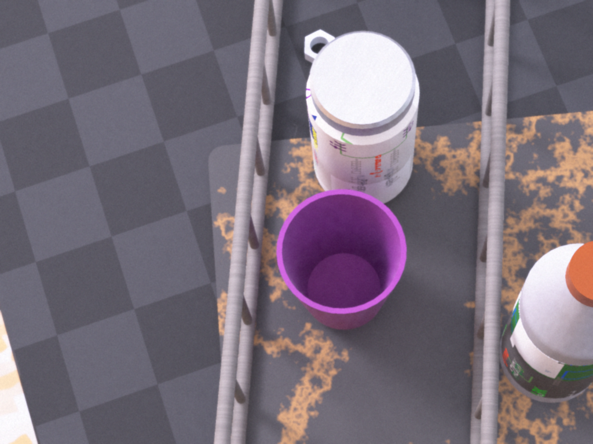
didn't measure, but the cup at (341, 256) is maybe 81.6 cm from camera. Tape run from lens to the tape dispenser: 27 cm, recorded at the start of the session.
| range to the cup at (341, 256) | 83.8 cm |
